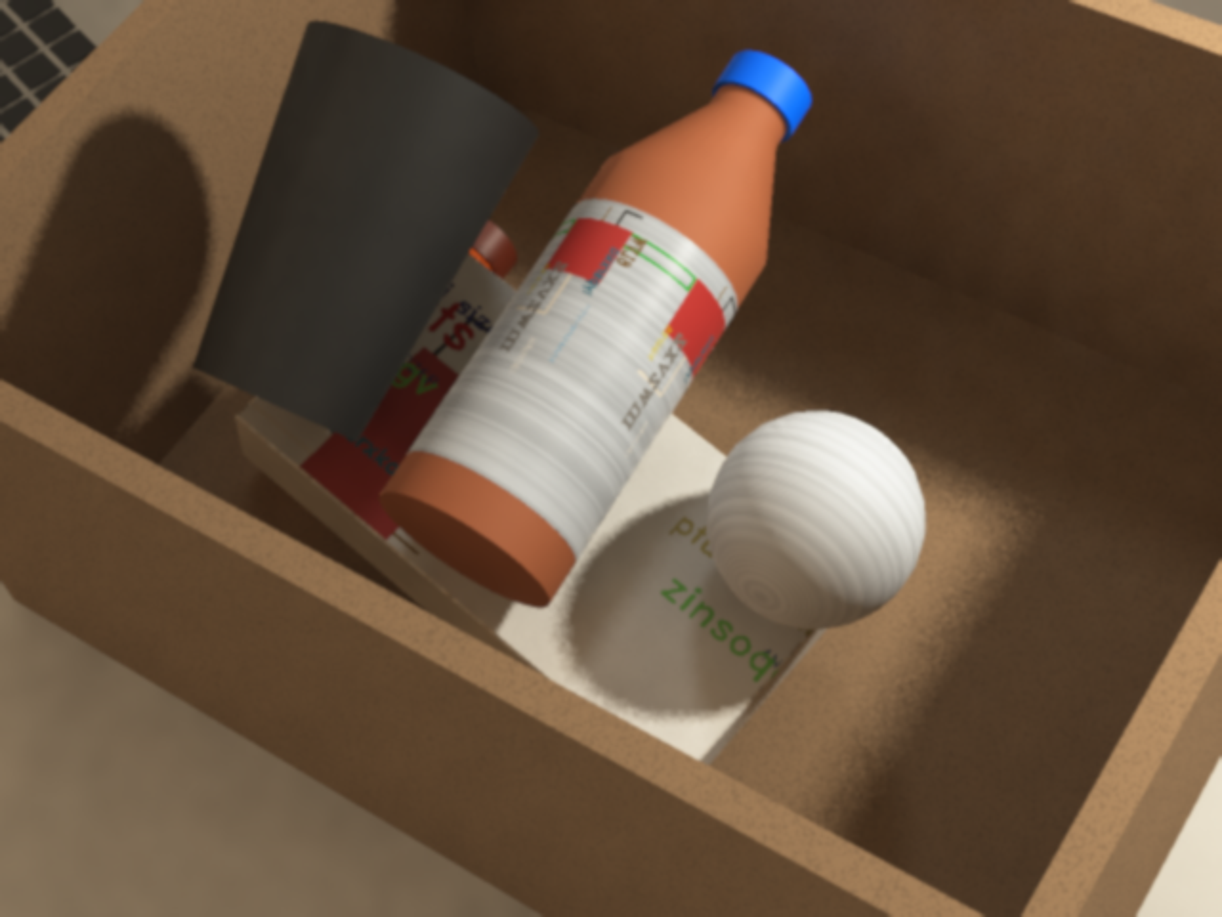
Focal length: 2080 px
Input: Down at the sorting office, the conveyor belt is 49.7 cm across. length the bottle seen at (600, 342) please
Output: I'd put the bottle seen at (600, 342) at 19.3 cm.
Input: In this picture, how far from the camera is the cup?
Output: 61.7 cm or so.
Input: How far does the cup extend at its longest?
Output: 11.2 cm or so.
